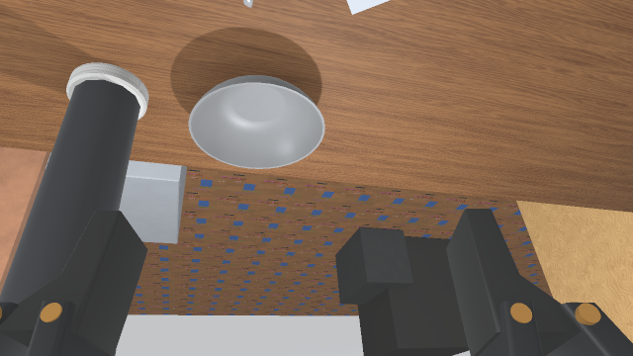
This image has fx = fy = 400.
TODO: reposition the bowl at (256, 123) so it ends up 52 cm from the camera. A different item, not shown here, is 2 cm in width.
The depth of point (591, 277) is 112.7 cm.
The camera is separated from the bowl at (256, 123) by 57.2 cm.
